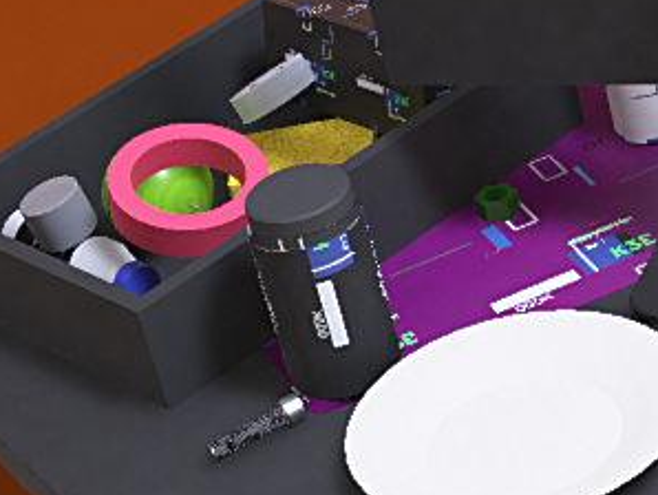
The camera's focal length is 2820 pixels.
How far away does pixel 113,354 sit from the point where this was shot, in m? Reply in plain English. Its depth is about 1.79 m.
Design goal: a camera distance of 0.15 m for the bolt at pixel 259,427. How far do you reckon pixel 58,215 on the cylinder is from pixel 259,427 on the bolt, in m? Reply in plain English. Somewhere around 0.24 m.
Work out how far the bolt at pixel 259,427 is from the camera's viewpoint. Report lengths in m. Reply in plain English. About 1.71 m.
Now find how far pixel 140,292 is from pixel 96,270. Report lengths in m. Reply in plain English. Roughly 0.03 m.
